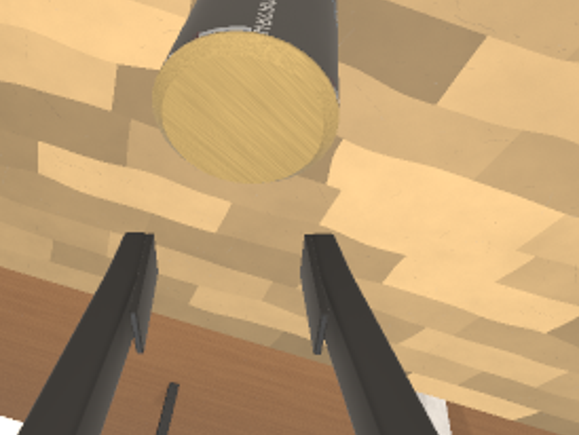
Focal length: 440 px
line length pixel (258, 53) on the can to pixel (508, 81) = 200 mm
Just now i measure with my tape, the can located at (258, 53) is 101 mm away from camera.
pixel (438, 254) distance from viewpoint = 378 mm
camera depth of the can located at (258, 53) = 101 mm
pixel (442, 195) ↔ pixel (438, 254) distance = 69 mm
